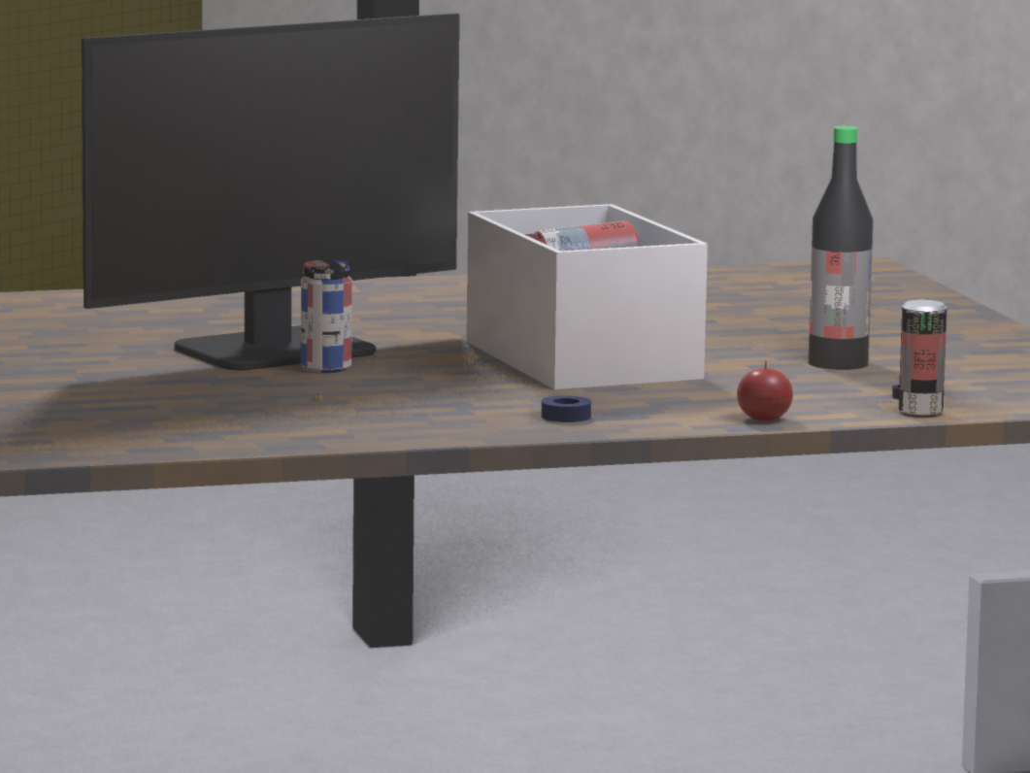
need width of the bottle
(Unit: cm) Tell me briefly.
The width across the bottle works out to 8 centimetres.
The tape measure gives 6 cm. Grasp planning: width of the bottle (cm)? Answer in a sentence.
The span of the bottle from edge to edge is 6 centimetres.
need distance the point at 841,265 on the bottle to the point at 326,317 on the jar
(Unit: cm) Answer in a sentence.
Going straight from the point at 841,265 on the bottle to the point at 326,317 on the jar covers 51 centimetres.
